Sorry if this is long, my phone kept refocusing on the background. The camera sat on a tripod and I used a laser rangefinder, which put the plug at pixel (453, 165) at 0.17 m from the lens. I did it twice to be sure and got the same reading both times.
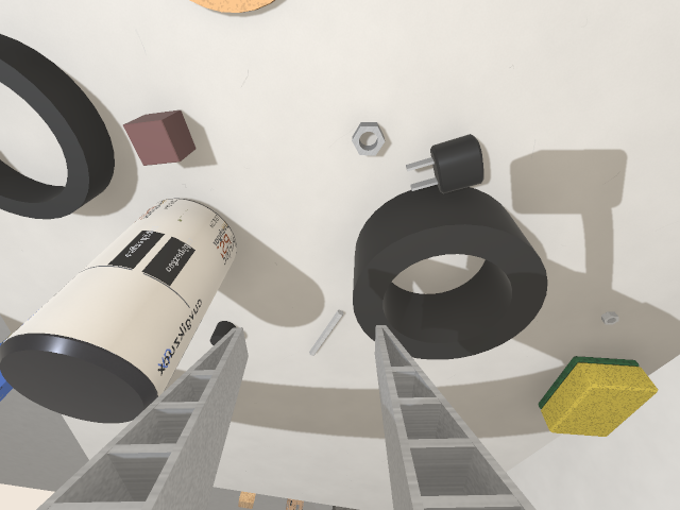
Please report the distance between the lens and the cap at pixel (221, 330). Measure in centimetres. Depth: 28.4 cm.
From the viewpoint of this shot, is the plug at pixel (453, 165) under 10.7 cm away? No.
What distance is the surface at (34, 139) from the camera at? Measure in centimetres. That's 20.1 cm.
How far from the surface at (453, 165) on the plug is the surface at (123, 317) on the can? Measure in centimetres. I get 17.3 cm.
